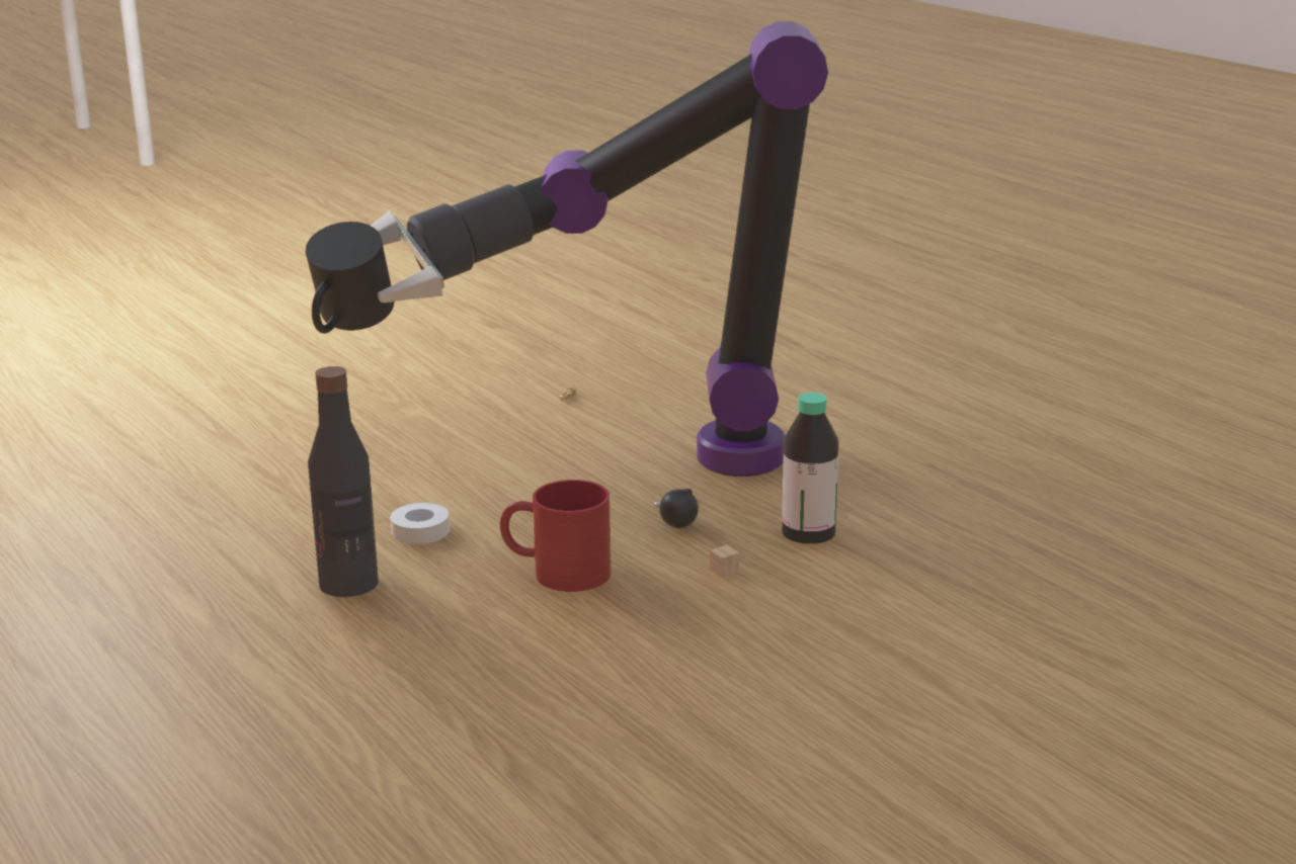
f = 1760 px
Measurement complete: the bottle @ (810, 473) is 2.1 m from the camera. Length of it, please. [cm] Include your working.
Distance from the camera ~ 210.0 cm, as given
Edges: (808, 543), (813, 393)
Apparent size = sqrt((813 - 808)**2 + (543 - 393)**2) = 150 px
Actual size = distance from the camera * apparent size / focal length = 210.0 * 150 / 1760 = 17.9 cm
